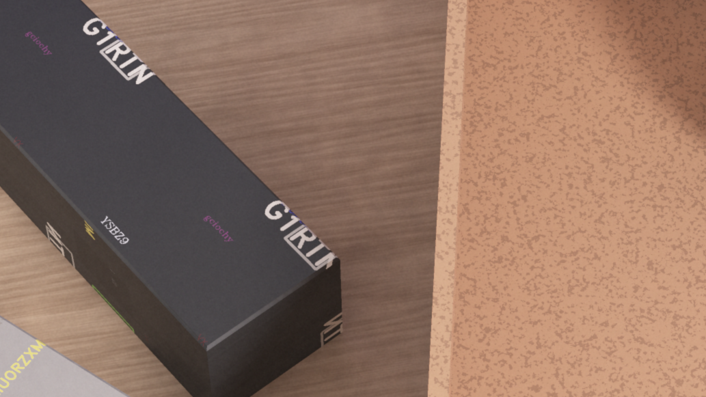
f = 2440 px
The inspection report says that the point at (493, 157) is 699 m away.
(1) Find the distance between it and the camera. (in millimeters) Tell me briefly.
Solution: 699 m can't be right. It looks like about 699 mm.
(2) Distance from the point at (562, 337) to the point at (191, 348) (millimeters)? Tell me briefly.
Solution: Straight line: 103 mm.
